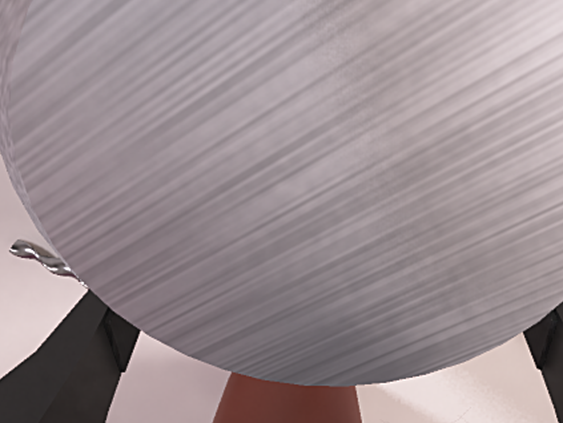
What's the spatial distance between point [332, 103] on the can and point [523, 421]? Point [332, 103] on the can and point [523, 421] are 277 millimetres apart.
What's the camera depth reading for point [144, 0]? Point [144, 0] is at a depth of 42 millimetres.
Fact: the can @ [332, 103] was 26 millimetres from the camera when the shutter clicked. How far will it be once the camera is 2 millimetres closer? That comes to 24 millimetres.
